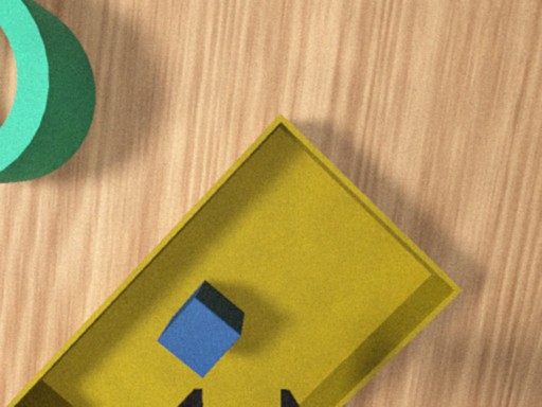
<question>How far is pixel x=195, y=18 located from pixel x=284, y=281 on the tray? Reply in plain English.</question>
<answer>~15.9 centimeters</answer>
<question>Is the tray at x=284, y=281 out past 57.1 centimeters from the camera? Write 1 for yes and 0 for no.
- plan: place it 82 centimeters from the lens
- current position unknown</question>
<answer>0</answer>
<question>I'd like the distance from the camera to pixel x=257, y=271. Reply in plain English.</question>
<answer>Roughly 23.2 centimeters from the viewpoint.</answer>
